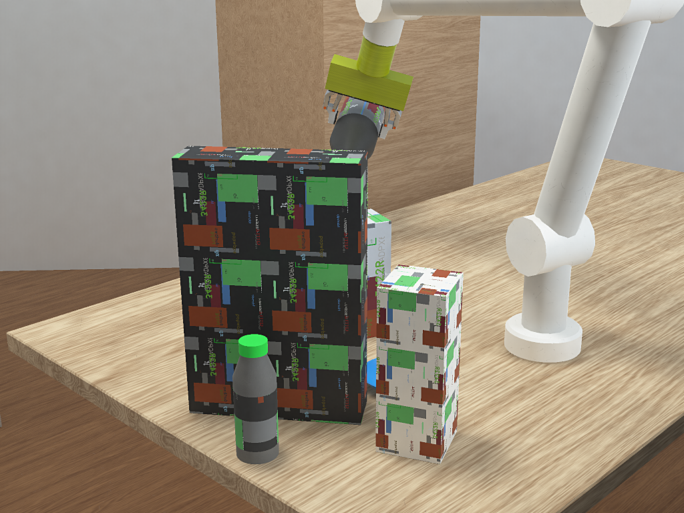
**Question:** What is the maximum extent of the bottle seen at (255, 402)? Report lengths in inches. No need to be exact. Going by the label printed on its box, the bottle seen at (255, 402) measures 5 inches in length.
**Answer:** 5 inches

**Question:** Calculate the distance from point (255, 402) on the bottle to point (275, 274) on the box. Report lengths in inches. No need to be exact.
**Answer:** 5 inches

